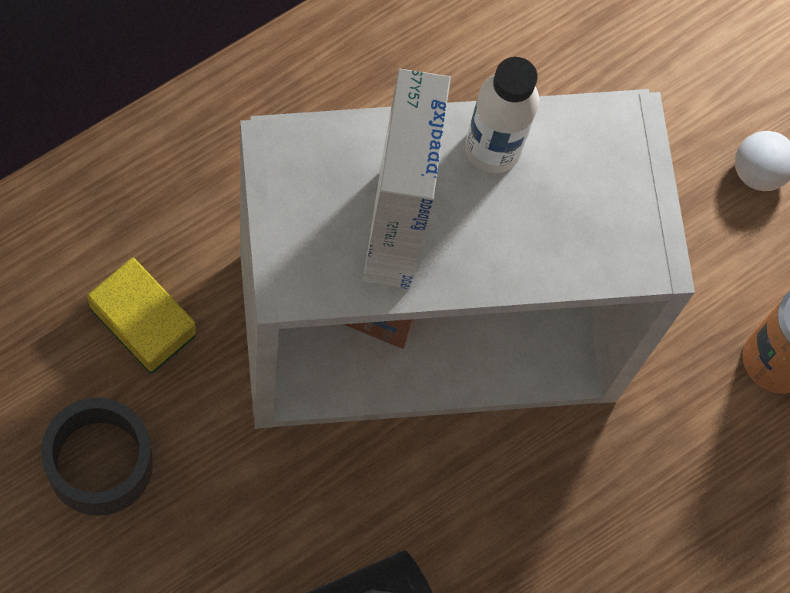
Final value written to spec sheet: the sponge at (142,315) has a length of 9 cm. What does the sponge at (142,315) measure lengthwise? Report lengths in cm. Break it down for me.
Physical size = 9.0 cm (your figure)
There's nothing to calculate: the length is 9.0 cm.
